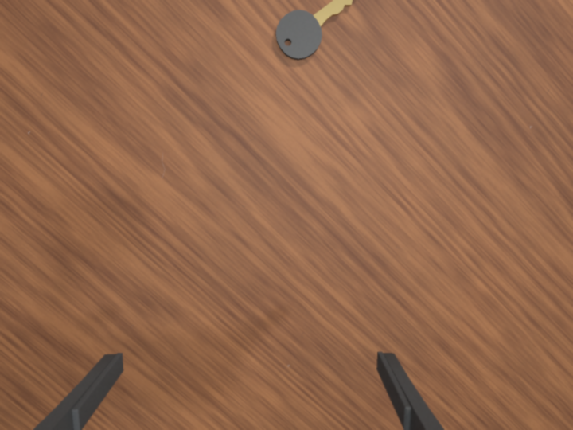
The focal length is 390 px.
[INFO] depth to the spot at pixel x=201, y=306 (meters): 0.24
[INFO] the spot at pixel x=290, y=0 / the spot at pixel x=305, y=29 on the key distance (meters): 0.02
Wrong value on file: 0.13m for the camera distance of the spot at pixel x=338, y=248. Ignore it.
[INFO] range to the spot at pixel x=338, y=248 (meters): 0.24
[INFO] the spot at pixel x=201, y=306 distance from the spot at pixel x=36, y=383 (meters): 0.12
